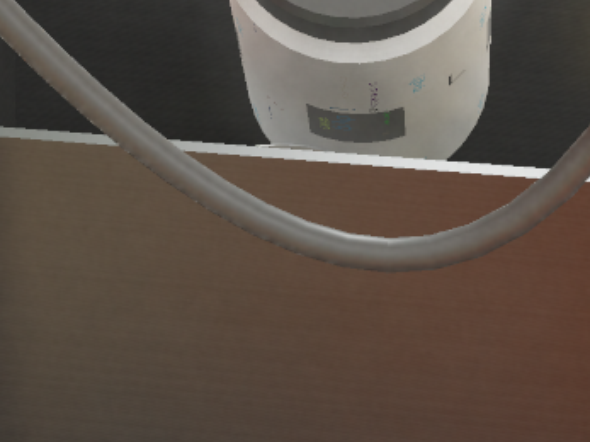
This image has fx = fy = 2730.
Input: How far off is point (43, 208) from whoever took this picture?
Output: 68.7 centimeters
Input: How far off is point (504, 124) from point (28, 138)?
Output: 23.8 centimeters
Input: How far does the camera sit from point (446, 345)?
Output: 69.1 centimeters
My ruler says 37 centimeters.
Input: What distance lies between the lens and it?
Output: 37 centimeters
